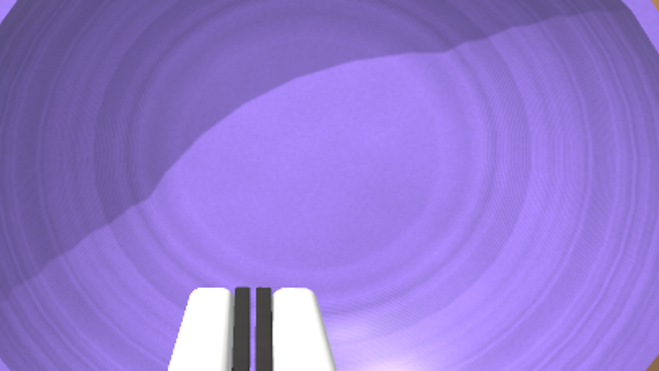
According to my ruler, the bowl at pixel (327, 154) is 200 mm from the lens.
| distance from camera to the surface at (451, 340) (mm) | 214 |
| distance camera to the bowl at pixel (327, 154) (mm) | 200 |
